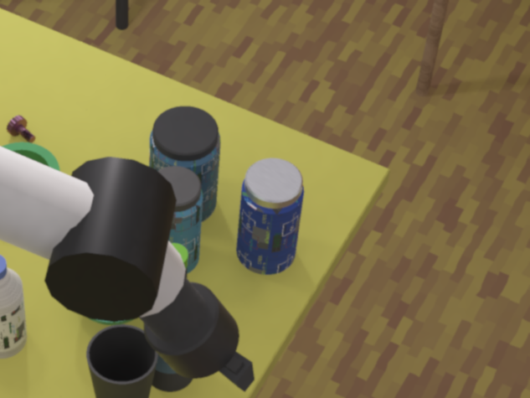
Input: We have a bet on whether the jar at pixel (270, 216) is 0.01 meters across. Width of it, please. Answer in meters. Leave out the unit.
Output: 0.07
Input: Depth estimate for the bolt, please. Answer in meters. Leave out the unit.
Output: 2.15
